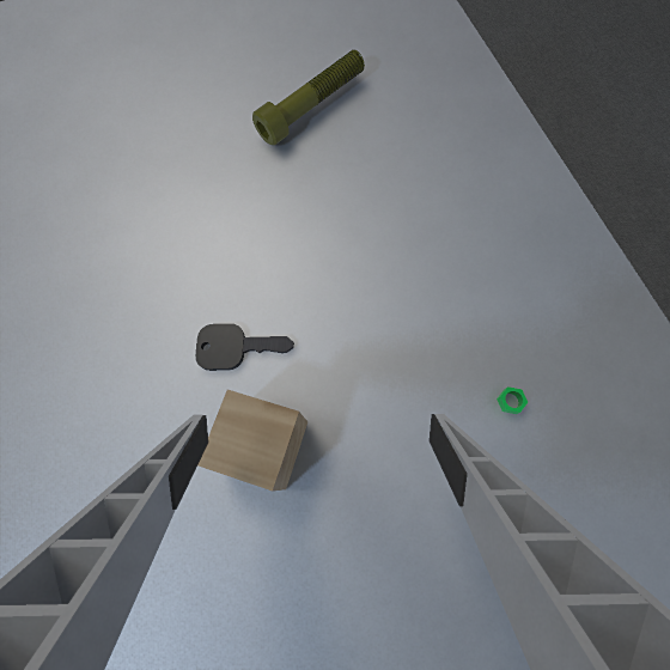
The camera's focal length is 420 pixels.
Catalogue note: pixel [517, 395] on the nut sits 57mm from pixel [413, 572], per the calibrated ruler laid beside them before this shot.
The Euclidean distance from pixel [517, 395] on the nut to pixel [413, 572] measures 57mm.
